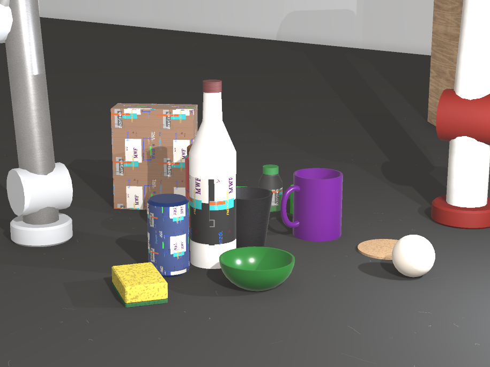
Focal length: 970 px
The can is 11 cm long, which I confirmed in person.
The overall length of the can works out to 11 cm.
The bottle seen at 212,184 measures 6 cm across.
